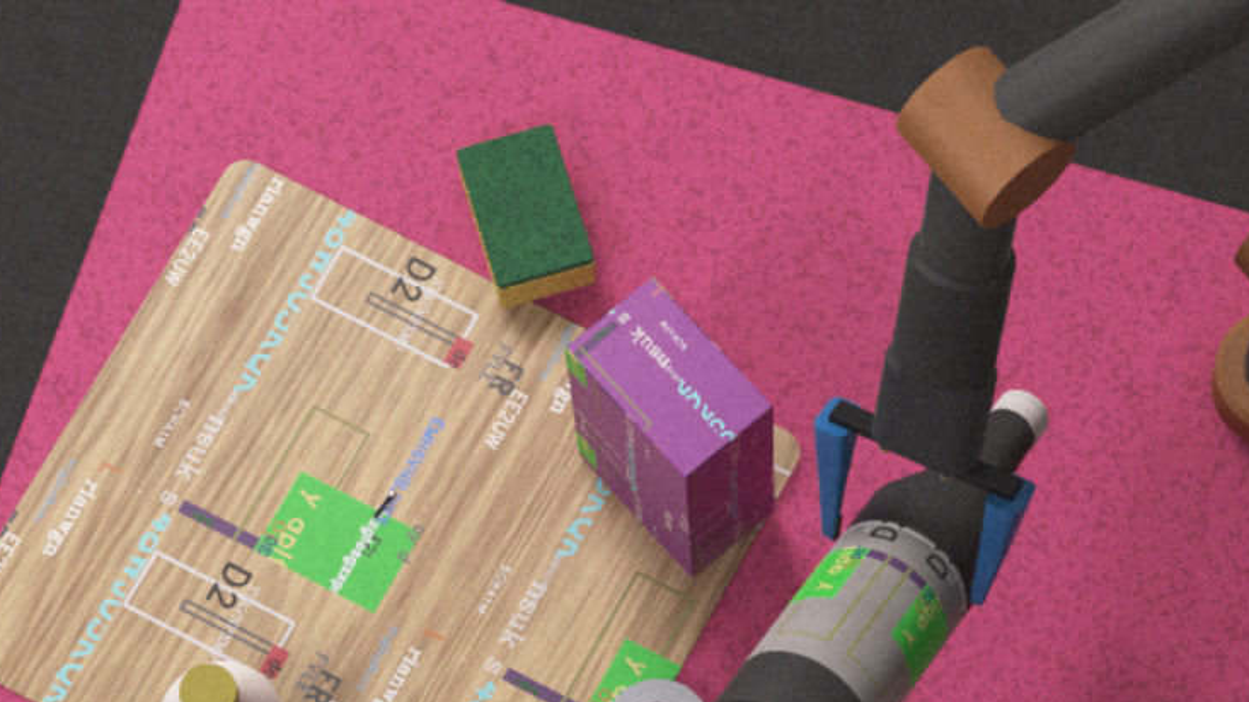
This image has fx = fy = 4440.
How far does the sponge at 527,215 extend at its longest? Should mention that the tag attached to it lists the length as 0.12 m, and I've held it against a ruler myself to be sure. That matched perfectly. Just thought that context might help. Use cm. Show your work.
Actual span = 12.0 cm (as stated)
No estimate is needed, so the answer is 12.0 cm.
